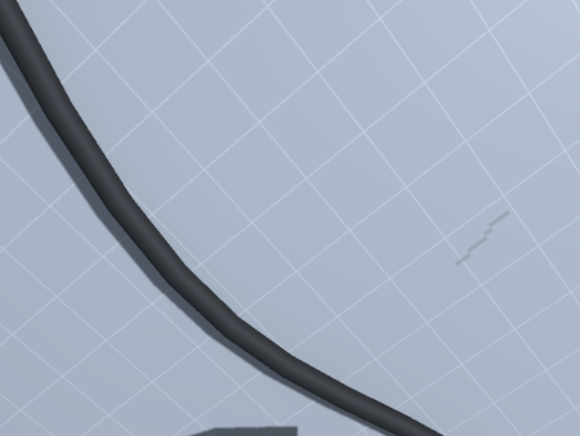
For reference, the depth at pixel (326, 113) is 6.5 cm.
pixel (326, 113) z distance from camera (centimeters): 6.5
